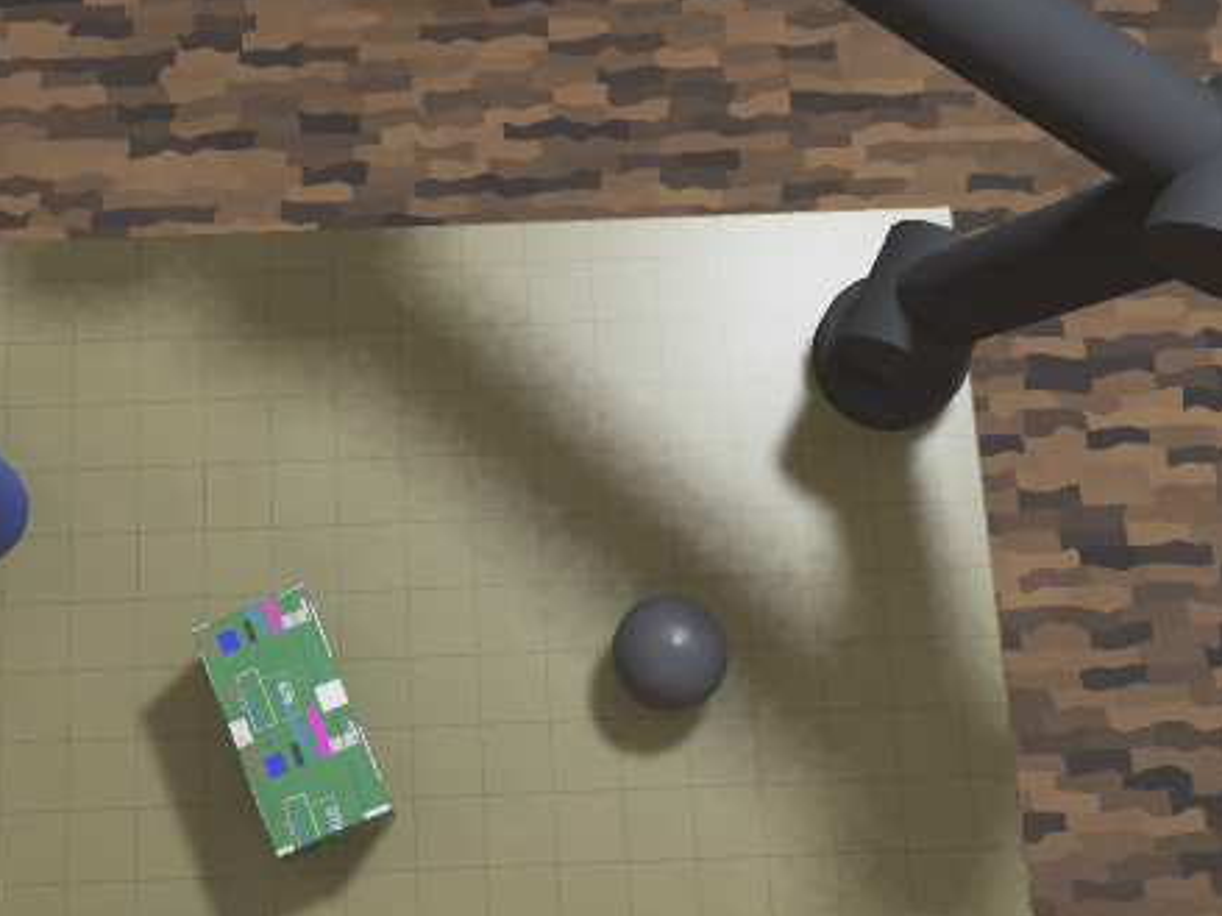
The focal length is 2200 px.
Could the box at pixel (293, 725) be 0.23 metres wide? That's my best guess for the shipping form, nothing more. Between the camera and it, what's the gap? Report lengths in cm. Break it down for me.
Real size: about 6.5 cm
Opposite edges: (237, 746), (348, 702)
Apparent size = sqrt((348 - 237)^2 + (746 - 702)^2) = 119 px
Depth = focal length * real size / apparent size = 2200 * 6.5 / 119 = 120.2 cm
